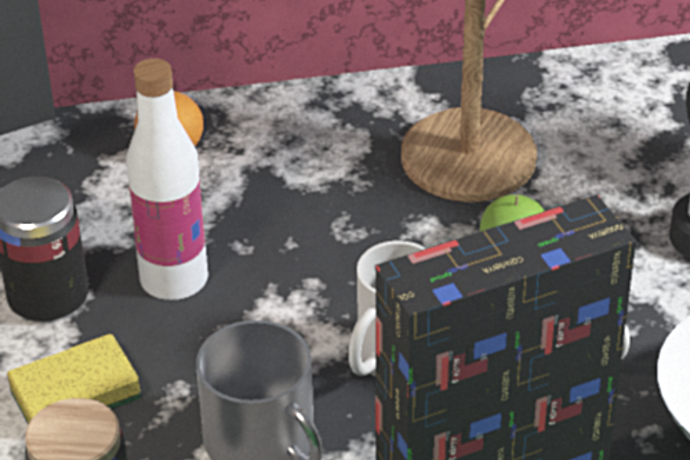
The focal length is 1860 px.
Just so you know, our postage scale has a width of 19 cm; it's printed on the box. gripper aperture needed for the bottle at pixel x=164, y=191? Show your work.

Distance from the camera ~ 157.3 cm
Endpoints: (128, 183), (198, 174)
Size in the image = sqrt((198 - 128)**2 + (183 - 174)**2) = 71 px
Real size = distance from the camera * size in the image / focal length = 157.3 * 71 / 1860 = 6.0 cm
